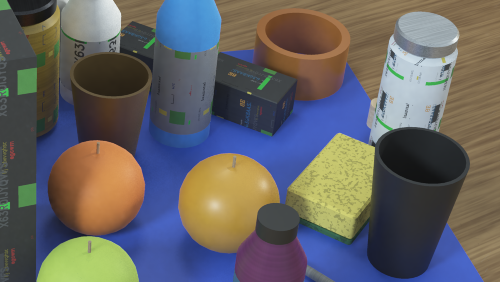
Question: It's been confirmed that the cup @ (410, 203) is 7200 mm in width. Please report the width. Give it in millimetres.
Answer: I think there's been a mix-up: it looks like 66 mm, not 7200 mm.

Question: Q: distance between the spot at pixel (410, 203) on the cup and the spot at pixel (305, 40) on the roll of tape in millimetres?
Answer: 345 mm

